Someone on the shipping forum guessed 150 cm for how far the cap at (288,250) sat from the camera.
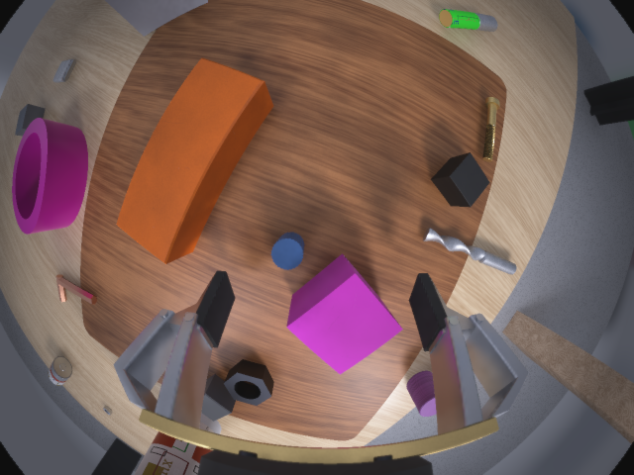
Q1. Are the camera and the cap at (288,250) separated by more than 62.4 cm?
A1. no

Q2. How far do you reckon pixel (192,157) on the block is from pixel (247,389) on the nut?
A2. 16.9 cm

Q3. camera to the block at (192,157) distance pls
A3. 10 cm

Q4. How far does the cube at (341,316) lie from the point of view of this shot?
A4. 10.7 cm

